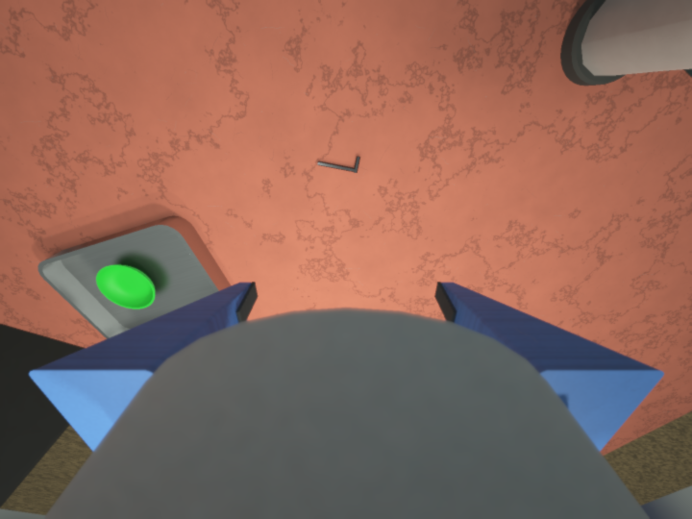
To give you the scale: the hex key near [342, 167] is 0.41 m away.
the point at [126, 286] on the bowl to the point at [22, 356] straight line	1.152 m.
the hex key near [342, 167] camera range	0.41 m.
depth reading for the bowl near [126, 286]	0.51 m.
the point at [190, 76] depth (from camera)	0.354 m.
